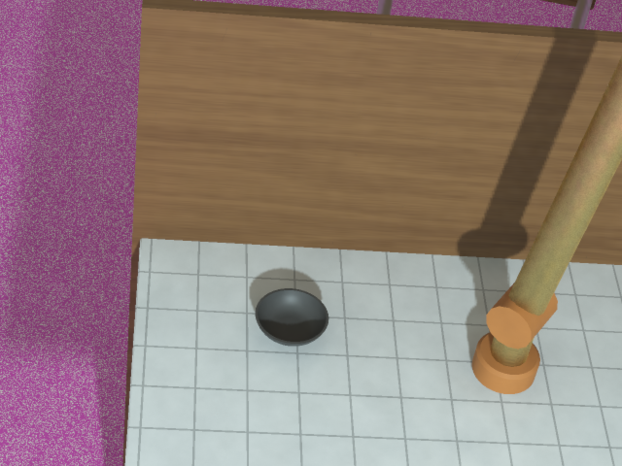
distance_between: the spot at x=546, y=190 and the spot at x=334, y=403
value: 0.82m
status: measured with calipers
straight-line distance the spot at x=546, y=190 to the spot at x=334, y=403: 0.82m
